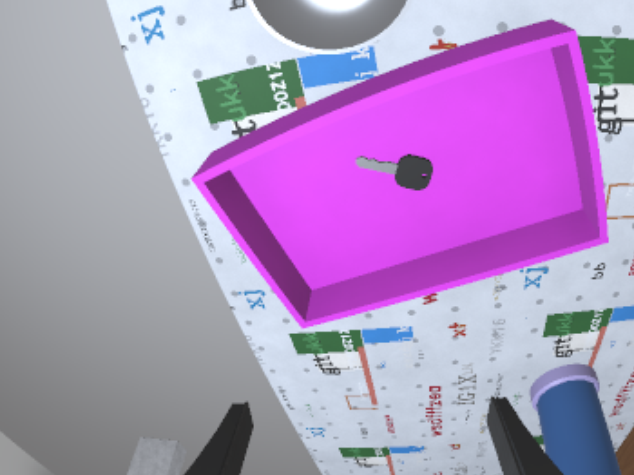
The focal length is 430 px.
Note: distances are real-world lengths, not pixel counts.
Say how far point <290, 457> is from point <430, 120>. Estimated: 2705 millimeters.
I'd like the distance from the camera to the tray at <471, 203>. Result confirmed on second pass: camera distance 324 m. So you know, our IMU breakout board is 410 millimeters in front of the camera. About 324 millimeters, going by the photo. Is 324 m a typo?
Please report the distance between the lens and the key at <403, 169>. Its depth is about 312 millimeters.
